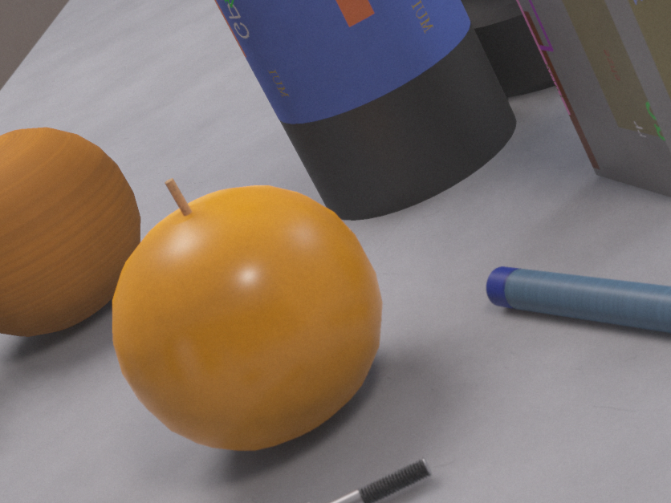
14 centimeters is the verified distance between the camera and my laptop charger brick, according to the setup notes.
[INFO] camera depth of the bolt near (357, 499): 35.2 centimeters.
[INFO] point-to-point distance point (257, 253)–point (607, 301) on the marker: 8.7 centimeters.
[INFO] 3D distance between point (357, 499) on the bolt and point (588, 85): 14.6 centimeters.
